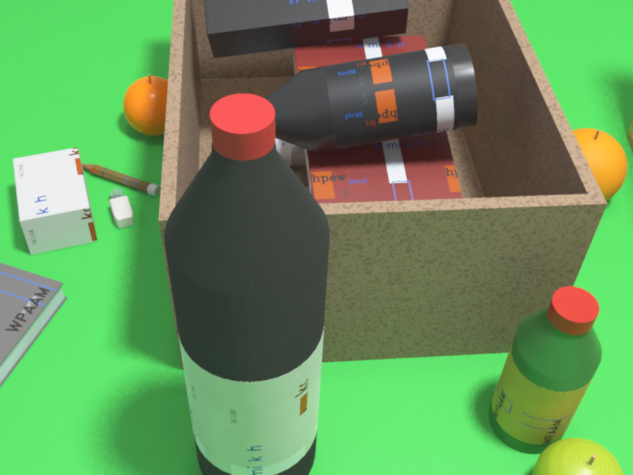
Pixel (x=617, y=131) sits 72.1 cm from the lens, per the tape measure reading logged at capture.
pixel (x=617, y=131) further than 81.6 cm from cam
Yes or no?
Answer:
no
